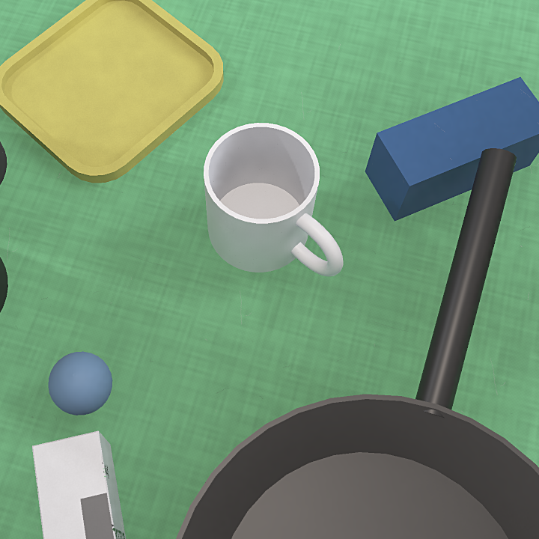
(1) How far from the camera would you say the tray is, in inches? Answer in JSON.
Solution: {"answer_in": 22.8}
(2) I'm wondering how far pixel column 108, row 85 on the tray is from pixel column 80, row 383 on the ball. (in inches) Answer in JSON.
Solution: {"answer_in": 9.8}
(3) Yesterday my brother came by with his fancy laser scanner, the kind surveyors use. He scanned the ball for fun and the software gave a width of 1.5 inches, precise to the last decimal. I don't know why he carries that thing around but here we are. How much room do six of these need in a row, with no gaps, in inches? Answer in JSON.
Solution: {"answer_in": 9}
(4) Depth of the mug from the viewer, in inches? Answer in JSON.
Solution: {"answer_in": 21.3}
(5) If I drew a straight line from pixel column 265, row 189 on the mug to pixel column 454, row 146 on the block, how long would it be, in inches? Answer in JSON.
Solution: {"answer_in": 5.3}
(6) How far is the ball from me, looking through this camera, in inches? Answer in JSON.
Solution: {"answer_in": 17.7}
